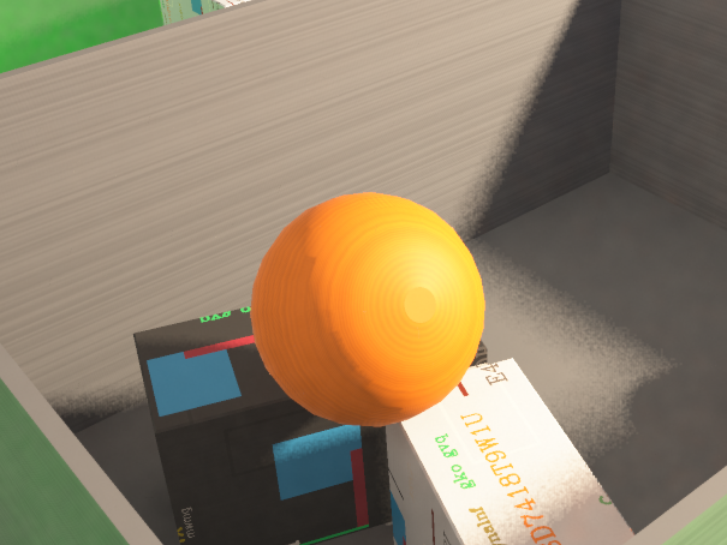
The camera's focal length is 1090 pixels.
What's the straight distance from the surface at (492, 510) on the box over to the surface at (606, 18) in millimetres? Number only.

347

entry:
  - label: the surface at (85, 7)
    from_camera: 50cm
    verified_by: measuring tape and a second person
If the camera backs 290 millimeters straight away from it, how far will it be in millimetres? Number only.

790

